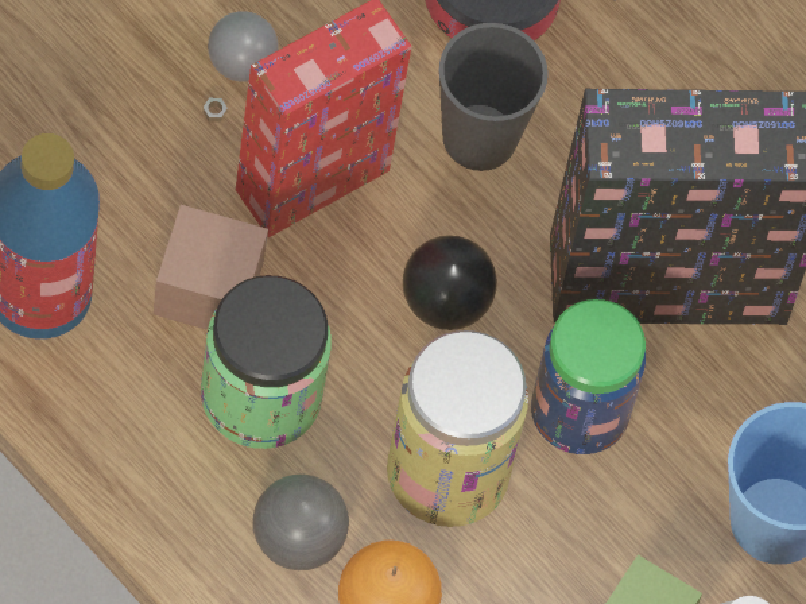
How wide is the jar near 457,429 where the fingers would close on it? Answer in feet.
0.2 feet
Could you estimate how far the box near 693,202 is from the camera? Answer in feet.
11.6 feet
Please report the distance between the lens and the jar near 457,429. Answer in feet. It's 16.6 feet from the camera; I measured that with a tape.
16.6 feet
